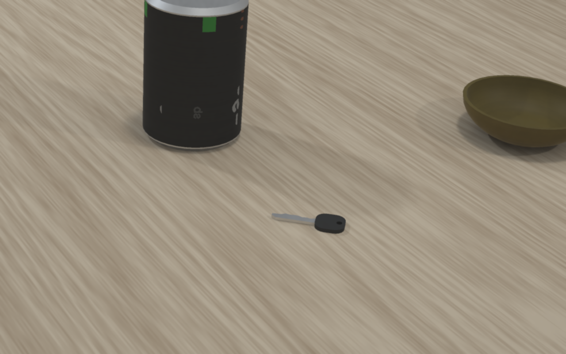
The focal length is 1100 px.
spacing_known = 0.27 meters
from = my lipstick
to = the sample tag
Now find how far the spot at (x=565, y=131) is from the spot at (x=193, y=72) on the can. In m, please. 0.281
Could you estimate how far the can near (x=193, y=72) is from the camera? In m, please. 0.769
